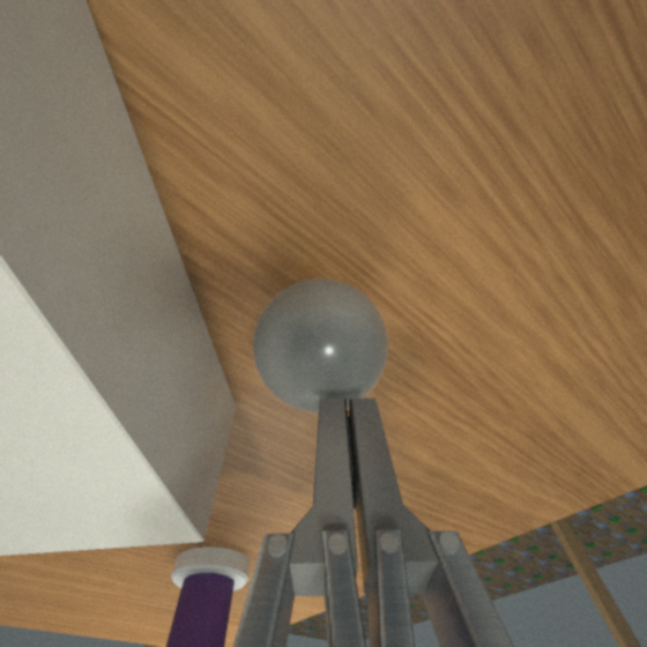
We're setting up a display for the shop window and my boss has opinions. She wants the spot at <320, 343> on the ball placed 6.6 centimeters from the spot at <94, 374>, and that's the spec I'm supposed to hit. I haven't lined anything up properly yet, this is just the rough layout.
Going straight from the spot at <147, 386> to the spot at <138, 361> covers 1.2 centimeters.
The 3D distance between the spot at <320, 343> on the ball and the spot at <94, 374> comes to 7.6 centimeters.
